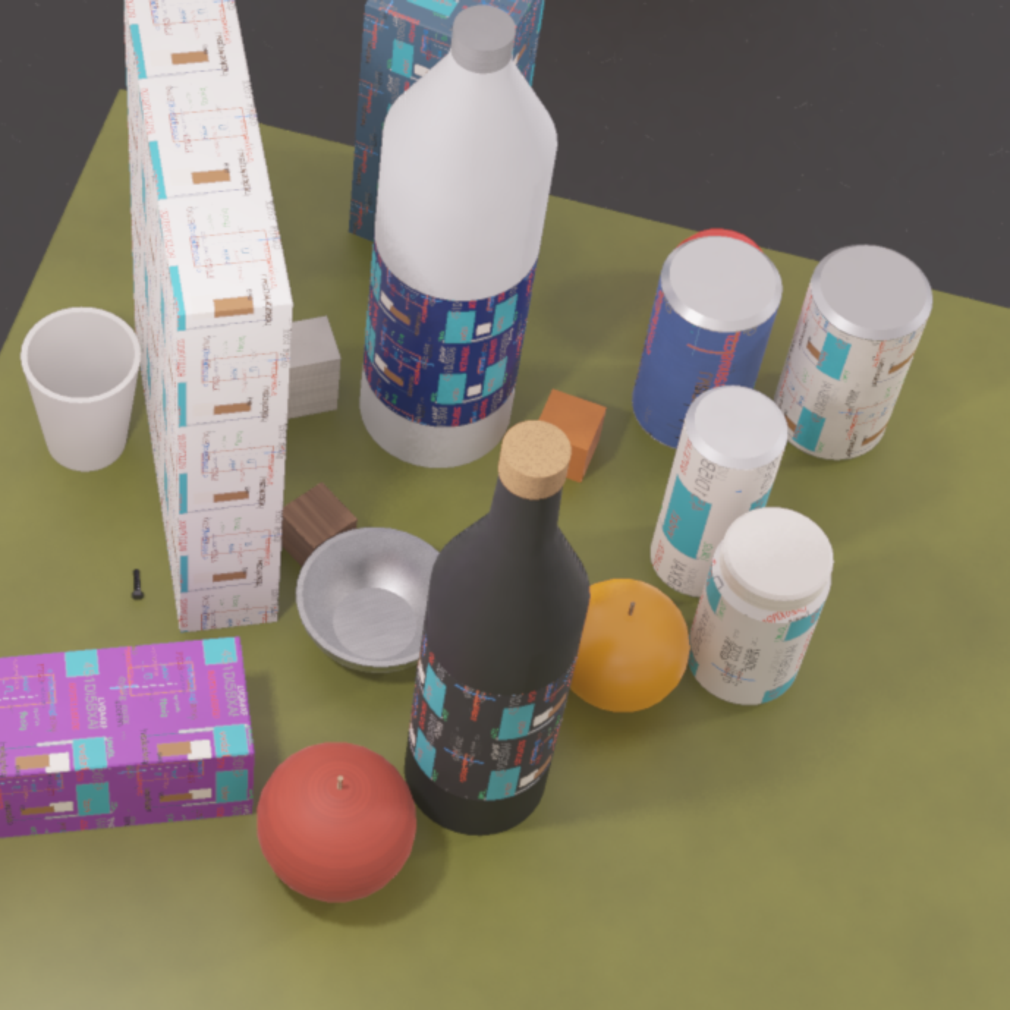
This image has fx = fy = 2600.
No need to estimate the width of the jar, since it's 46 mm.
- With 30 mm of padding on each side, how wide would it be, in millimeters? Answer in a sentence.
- Going by the figure you gave, it's 106 mm.
